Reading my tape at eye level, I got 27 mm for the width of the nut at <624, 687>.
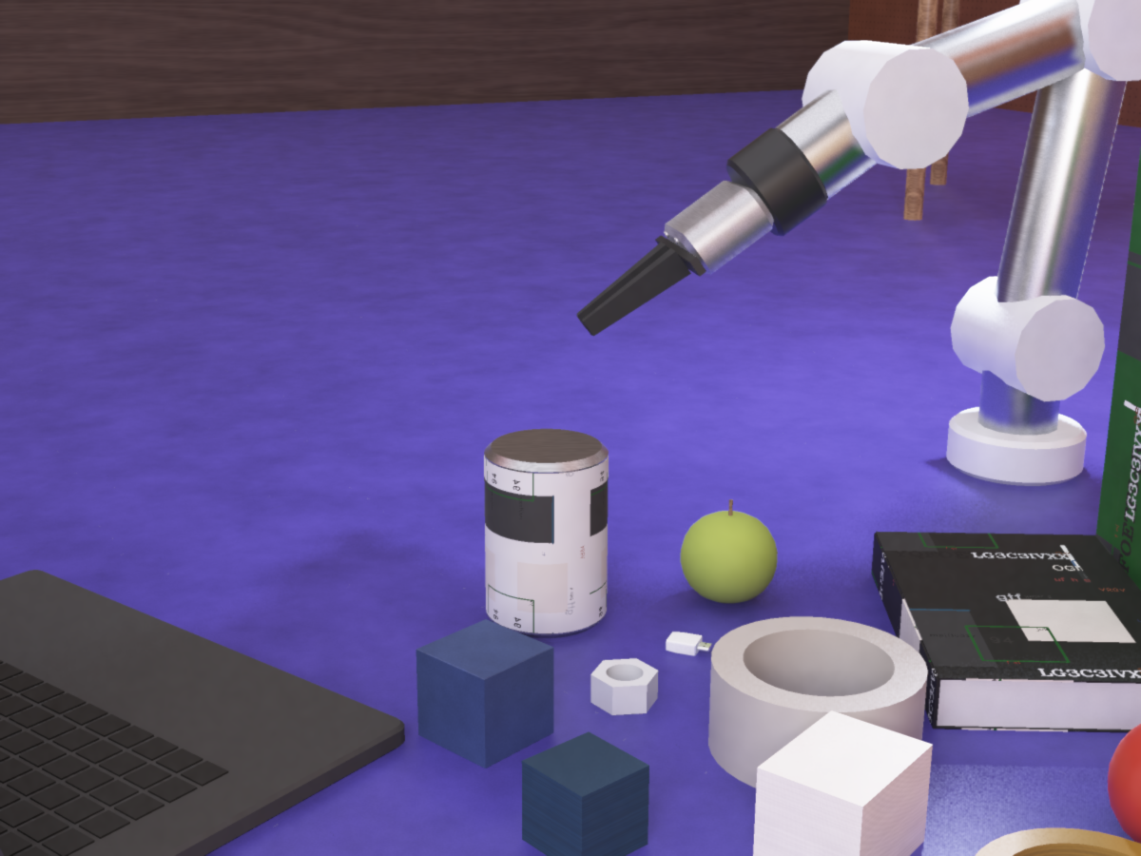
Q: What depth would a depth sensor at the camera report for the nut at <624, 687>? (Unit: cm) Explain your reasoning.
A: Real size = 2.7 cm, as given
Opposite edges: (590, 686), (657, 686)
Apparent size = 657 - 590 = 67 px
Focal length ~ 1530 px
Depth = focal length * real size / apparent size = 1530 * 2.7 / 67 = 61.7 cm
